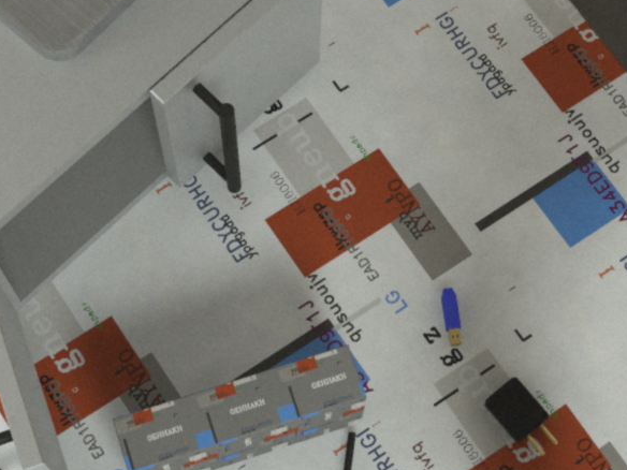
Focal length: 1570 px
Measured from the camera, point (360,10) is 1.26 meters away.
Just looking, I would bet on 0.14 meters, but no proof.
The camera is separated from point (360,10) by 1.26 meters.
